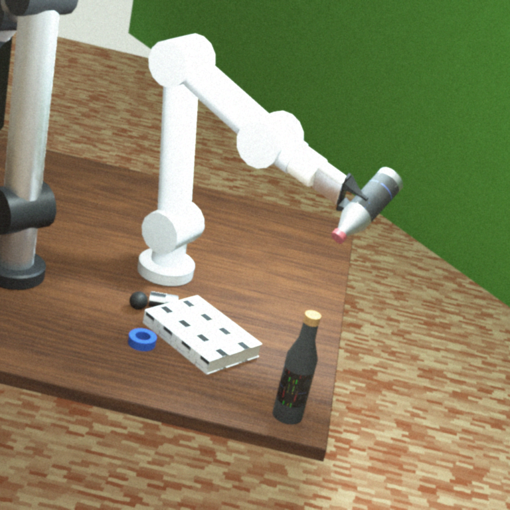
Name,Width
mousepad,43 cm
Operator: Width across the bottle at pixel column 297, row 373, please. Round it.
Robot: 6 cm
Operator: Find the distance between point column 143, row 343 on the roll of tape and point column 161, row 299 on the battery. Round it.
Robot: 18 cm
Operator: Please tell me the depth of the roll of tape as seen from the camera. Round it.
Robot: 220 cm
